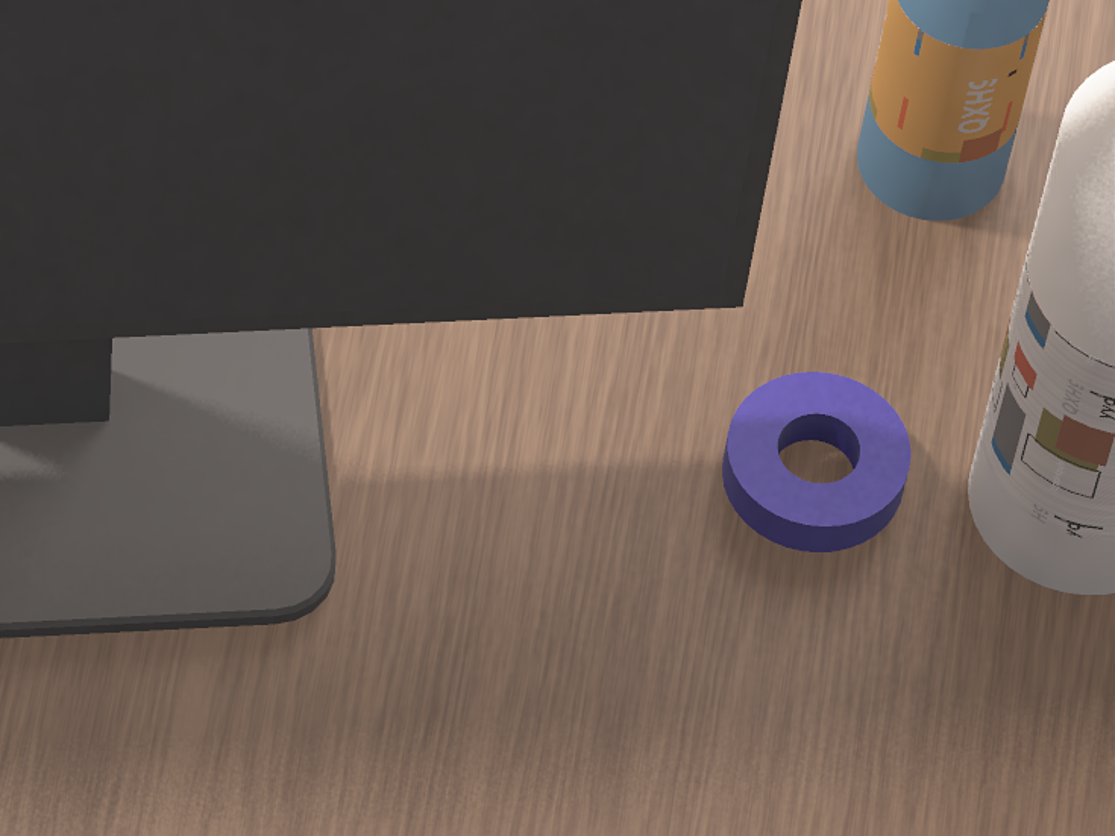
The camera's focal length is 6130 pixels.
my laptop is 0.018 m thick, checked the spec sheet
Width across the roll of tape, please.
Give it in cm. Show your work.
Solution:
Distance from the camera ≈ 235.8 cm
Opposite edges: (727, 441), (904, 483)
Apparent span = √((904 − 727)² + (483 − 441)²) = 182 px
Actual span = distance from the camera × apparent span ÷ focal length = 235.8 × 182 ÷ 6130 = 7.0 cm
